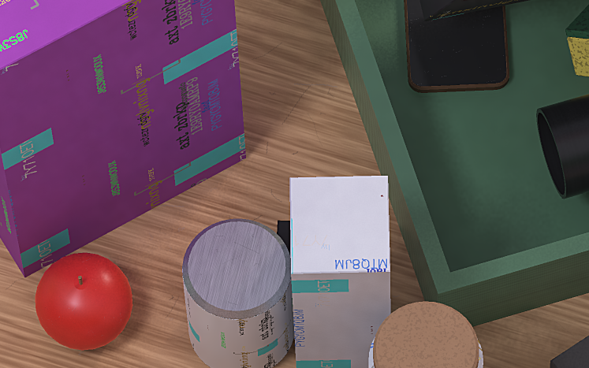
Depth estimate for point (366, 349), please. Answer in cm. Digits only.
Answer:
302
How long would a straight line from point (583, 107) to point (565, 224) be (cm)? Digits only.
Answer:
10
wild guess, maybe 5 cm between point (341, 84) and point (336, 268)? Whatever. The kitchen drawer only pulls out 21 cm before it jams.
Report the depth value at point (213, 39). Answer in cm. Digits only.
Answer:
297
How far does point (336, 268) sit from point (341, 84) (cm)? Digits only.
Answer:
31
